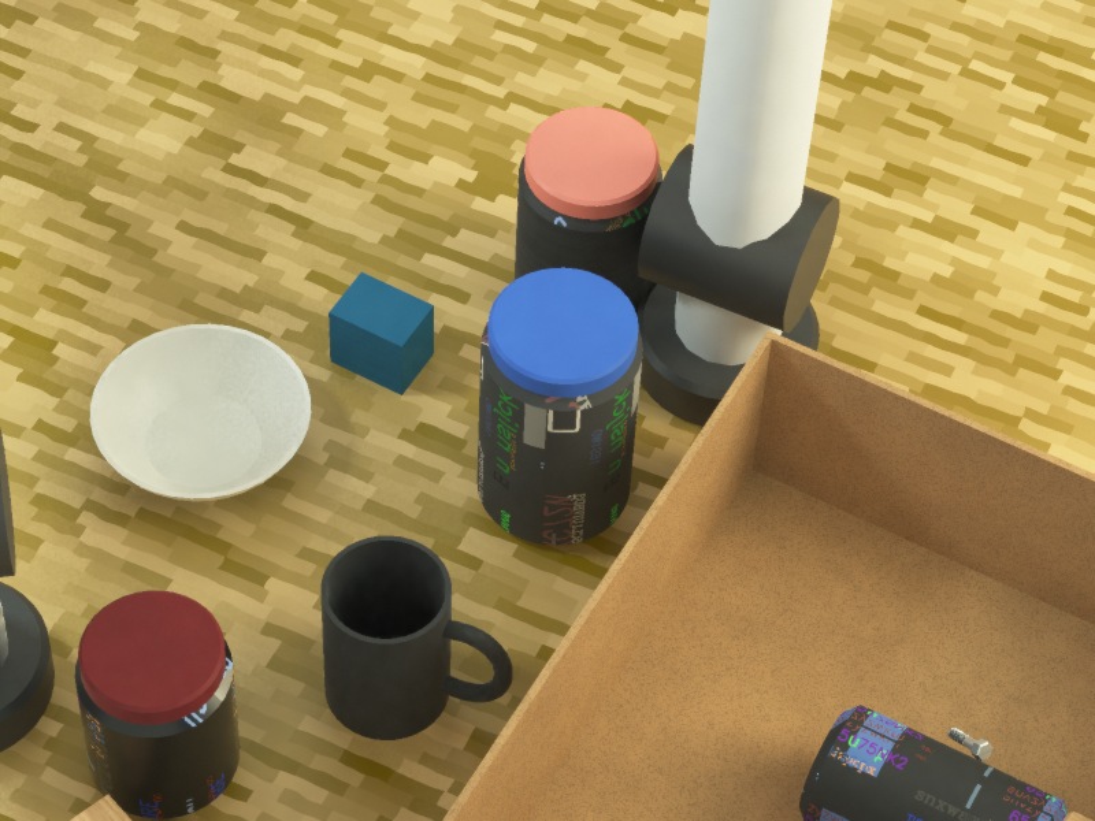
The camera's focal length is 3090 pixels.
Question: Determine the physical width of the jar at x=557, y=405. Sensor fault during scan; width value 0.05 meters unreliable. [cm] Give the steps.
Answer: Depth ≈ 163.4 cm
Edges: (479, 404), (637, 409)
Apparent size = √((637 − 479)² + (409 − 404)²) = 158 px
Real size = depth × apparent size ÷ focal length = 163.4 × 158 ÷ 3090 = 8.4 cm
